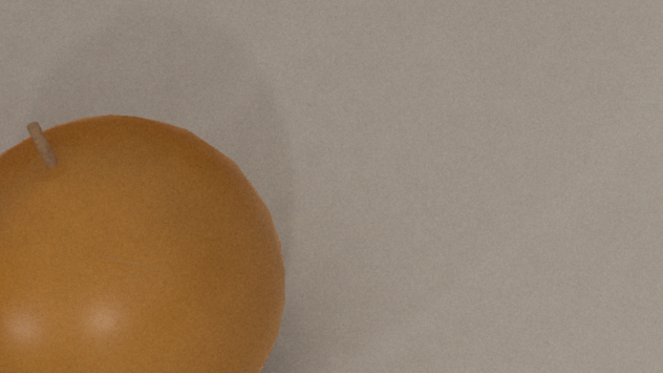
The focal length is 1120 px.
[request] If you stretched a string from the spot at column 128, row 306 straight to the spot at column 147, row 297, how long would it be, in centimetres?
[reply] 0.4 centimeters
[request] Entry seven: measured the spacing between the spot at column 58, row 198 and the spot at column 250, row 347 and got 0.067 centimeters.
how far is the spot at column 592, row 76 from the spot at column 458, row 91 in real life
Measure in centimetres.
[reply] 4 centimeters
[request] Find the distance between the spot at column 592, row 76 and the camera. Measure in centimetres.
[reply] 33.5 centimeters
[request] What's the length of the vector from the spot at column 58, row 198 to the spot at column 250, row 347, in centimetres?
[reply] About 5.1 centimeters, going by the photo. Is 0.067 centimeters a typo?
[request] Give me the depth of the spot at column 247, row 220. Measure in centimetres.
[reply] 24 centimeters
